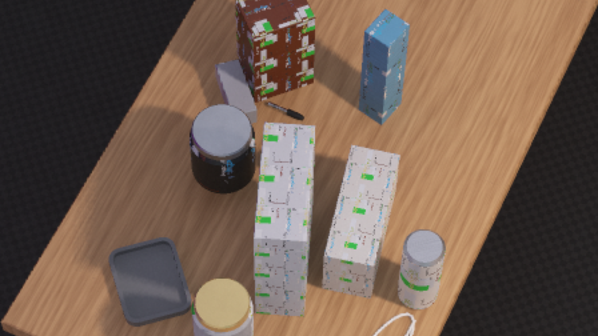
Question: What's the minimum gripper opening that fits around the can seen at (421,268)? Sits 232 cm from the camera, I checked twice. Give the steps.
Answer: Distance ≈ 232.0 cm (given)
Edges: (400, 266), (441, 272)
Size in pixels = √((441 - 400)² + (272 - 266)²) = 41 px
Focal length ≈ 1850 px
Real size = distance × size in pixels / focal length = 232.0 × 41 / 1850 = 5.1 cm
